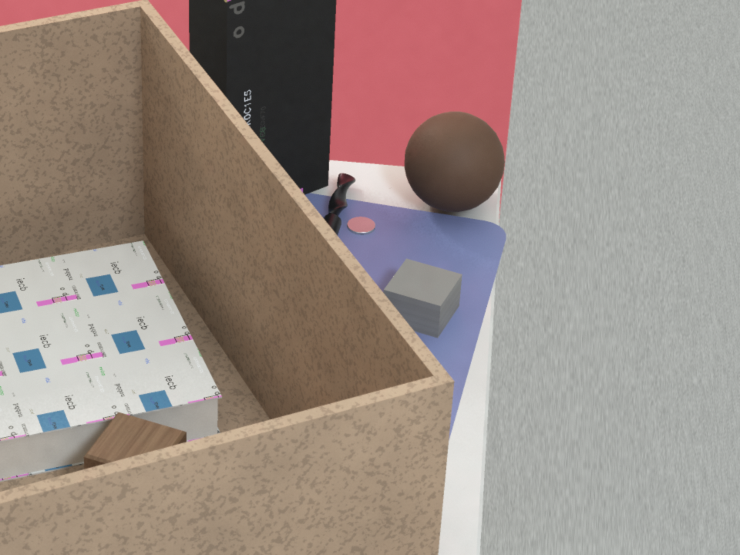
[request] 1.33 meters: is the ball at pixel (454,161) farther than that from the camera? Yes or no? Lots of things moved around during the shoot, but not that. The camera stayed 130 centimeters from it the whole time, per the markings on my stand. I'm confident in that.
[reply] no
